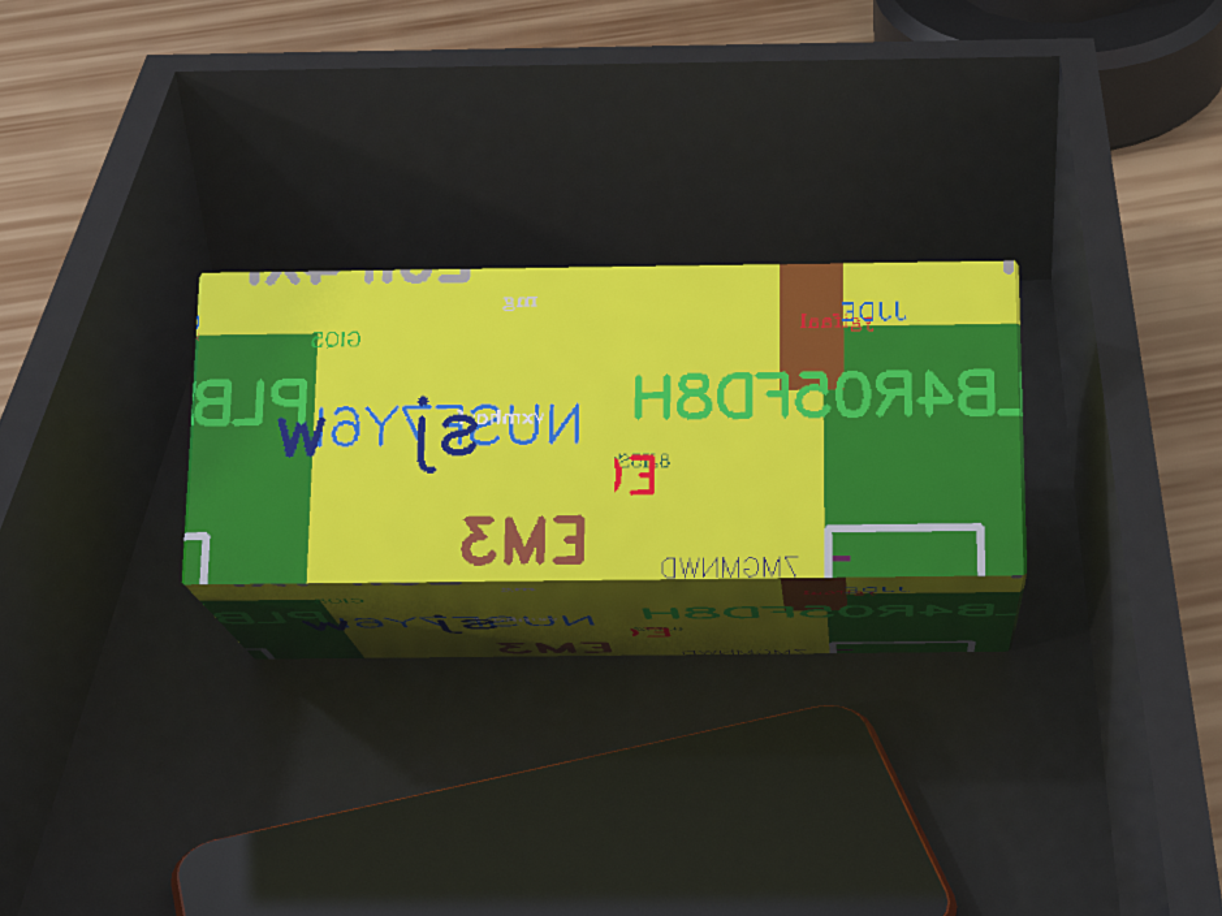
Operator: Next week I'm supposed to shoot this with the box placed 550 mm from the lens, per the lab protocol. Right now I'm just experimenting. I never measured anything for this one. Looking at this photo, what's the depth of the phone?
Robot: About 594 mm.
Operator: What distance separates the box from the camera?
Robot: About 606 mm.
